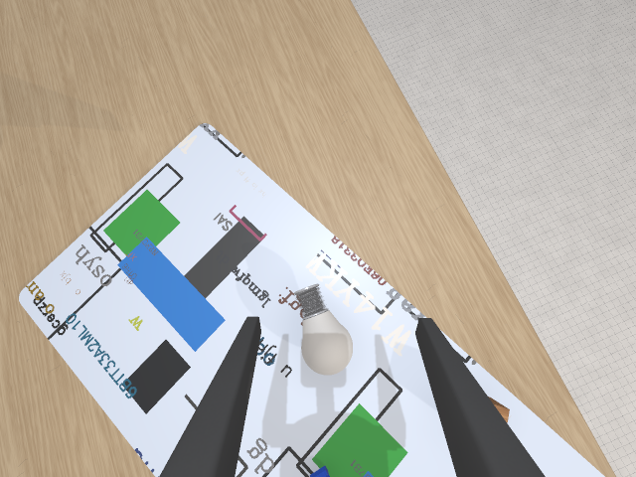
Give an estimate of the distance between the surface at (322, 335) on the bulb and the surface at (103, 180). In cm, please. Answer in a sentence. The vector from the surface at (322, 335) on the bulb to the surface at (103, 180) has a length of 30.4 cm.
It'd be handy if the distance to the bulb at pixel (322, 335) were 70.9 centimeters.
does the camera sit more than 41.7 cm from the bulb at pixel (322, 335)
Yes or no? no
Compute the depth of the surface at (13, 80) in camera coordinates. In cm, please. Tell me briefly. The depth of the surface at (13, 80) is 36.2 cm.
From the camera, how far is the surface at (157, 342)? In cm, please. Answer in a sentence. The camera is separated from the surface at (157, 342) by 28.5 cm.
